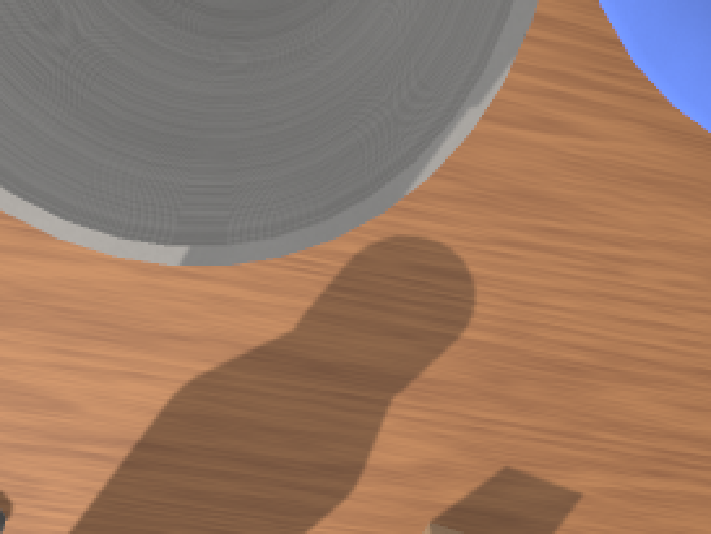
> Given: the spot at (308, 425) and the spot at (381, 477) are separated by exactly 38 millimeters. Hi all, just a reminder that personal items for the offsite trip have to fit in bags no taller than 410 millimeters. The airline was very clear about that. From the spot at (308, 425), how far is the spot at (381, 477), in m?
No need to estimate: it's 0.038 metres.
